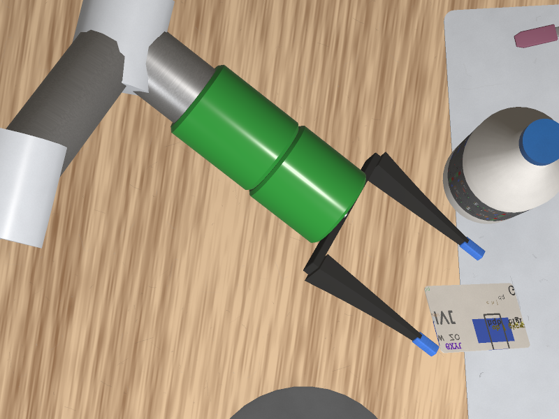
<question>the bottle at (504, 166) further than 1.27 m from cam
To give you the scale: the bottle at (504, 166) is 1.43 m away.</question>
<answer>Yes.</answer>
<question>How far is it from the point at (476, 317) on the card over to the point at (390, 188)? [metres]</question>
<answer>Roughly 0.15 m.</answer>
